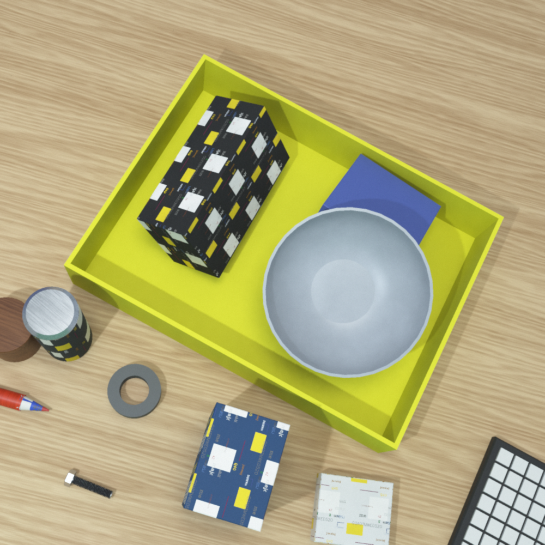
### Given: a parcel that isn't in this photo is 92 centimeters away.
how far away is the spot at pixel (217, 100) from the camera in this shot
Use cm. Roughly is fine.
Around 85 centimeters.

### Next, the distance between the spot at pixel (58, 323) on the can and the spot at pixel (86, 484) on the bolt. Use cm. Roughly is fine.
Just about 19 centimeters.

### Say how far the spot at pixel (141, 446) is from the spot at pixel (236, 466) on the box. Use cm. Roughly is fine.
That's roughly 19 centimeters.

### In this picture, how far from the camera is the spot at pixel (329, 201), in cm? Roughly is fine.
I'd say 83 centimeters.

